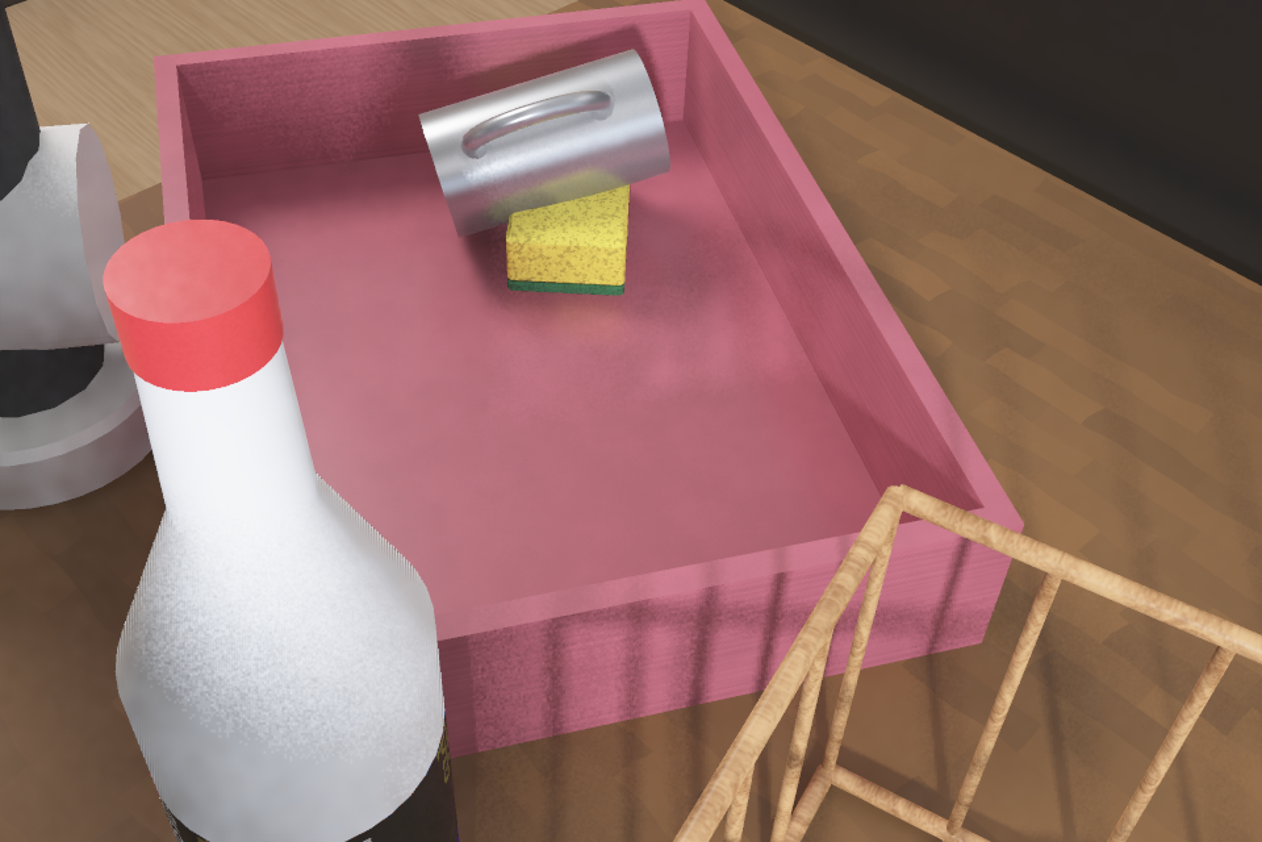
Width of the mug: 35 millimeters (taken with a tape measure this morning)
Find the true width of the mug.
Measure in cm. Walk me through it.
True span ~ 3.5 cm (given)
So the width is 3.5 cm.
